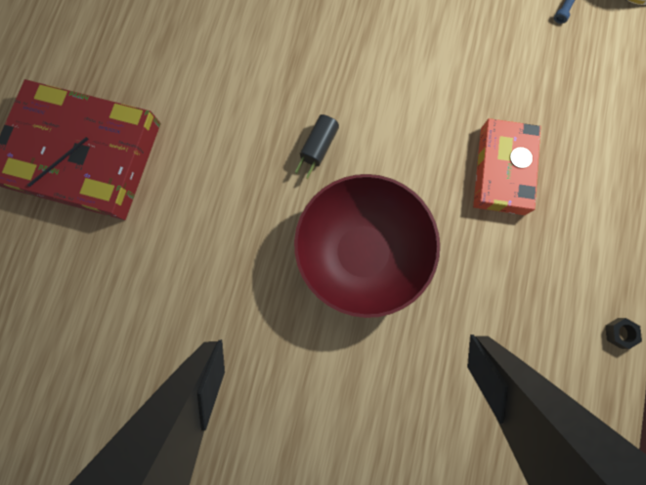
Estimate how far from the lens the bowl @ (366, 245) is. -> 18.1 inches
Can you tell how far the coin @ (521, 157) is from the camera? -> 17.8 inches
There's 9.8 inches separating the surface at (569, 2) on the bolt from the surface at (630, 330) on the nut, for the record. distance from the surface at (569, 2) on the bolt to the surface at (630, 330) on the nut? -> 9.8 inches
